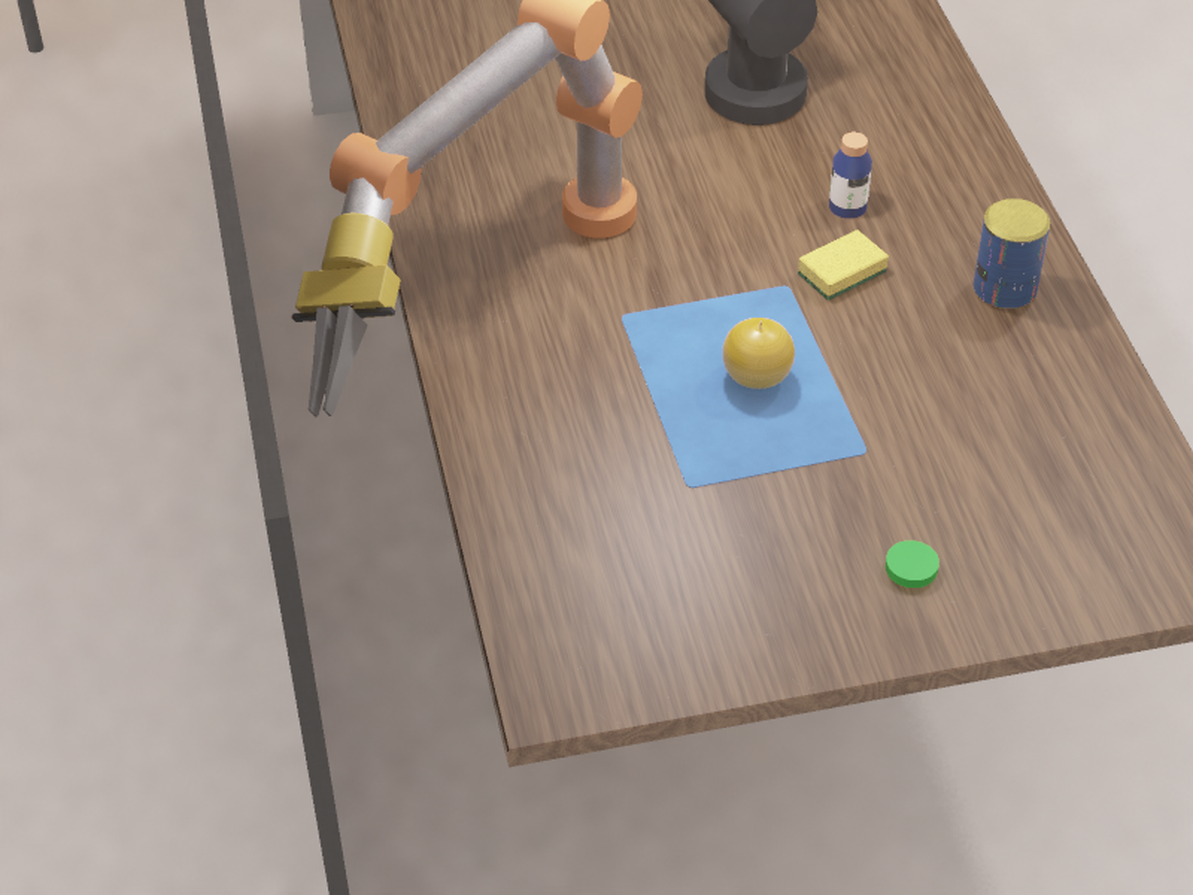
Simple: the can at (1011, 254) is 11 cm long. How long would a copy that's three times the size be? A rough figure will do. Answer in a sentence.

It works out to 33 cm.

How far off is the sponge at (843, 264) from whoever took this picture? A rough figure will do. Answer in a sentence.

That's 222 cm.

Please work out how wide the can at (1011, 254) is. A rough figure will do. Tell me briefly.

6 cm

